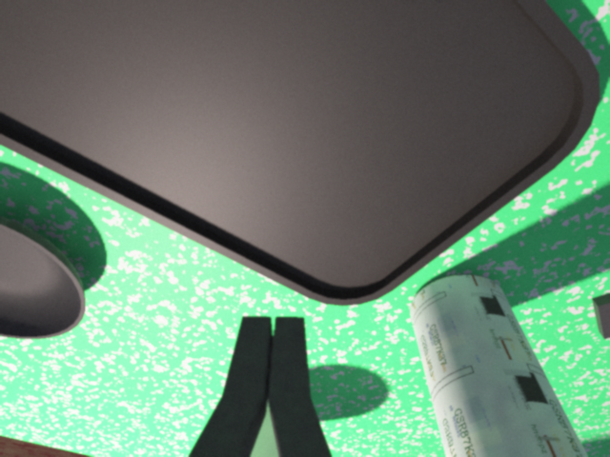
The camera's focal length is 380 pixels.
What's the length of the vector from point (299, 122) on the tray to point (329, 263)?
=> Estimated: 0.101 m.
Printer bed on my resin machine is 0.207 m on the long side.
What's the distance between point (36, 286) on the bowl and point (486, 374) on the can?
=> Approximately 0.297 m.
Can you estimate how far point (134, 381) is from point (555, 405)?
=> approx 0.336 m
